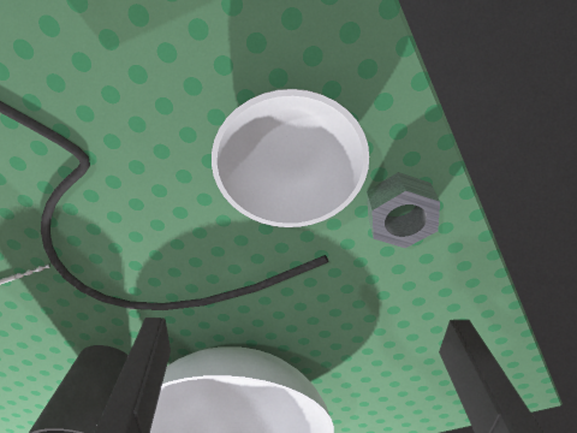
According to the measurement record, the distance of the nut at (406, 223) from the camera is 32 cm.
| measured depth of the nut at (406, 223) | 32 cm |
